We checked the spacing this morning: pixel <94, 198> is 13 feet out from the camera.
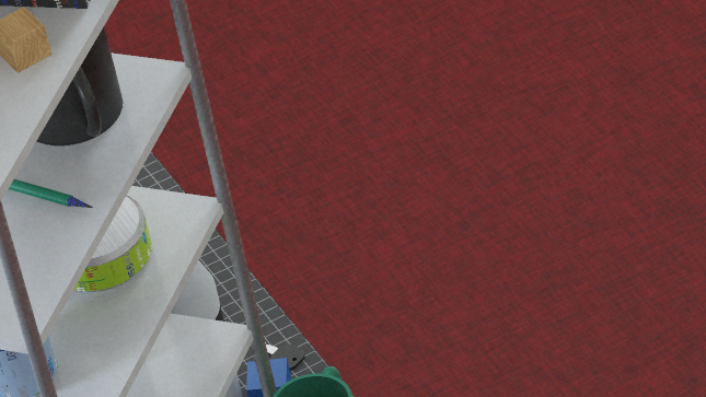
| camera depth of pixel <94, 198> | 13 feet. |
